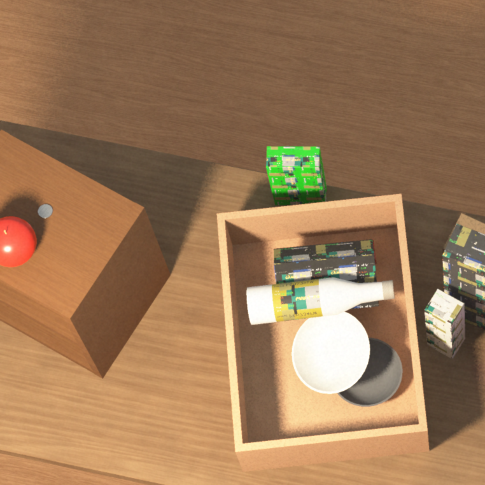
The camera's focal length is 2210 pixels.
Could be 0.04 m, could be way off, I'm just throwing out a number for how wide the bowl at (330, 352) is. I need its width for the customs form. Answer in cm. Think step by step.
Depth ≈ 354.7 cm
Opposite edges: (292, 361), (369, 347)
Size in the image = sqrt((369 - 292)^2 + (361 - 347)^2) = 78 px
True size = depth * size in the image / focal length = 354.7 * 78 / 2210 = 12.5 cm
